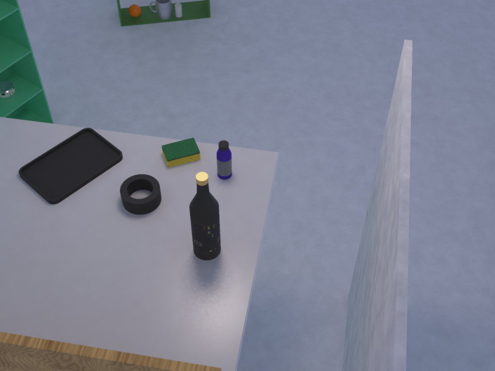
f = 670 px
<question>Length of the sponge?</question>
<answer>11 centimetres</answer>
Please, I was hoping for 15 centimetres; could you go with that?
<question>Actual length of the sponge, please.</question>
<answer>11 centimetres</answer>
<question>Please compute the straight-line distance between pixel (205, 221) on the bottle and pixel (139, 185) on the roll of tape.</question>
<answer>36 centimetres</answer>
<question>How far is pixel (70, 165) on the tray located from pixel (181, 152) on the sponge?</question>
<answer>34 centimetres</answer>
